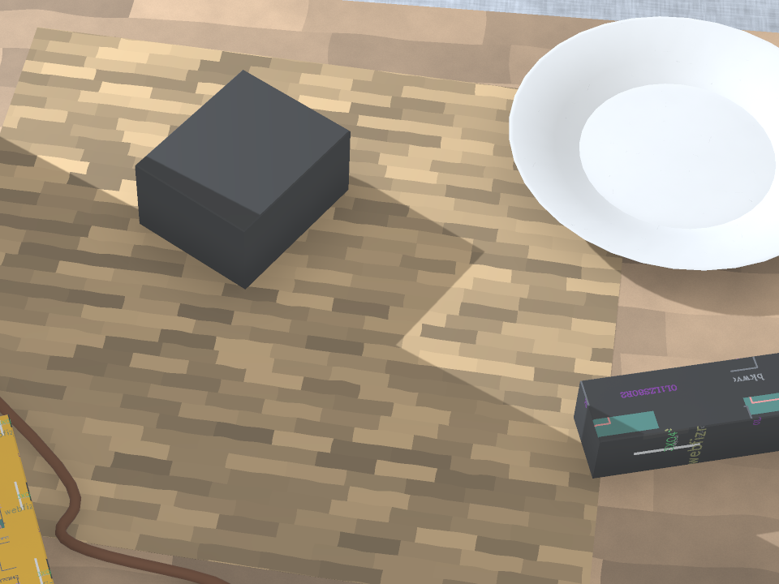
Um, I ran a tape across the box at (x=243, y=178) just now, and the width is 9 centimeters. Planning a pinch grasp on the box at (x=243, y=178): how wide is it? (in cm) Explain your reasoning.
Actual size = 9.0 cm (your figure)
So the width is 9.0 cm.
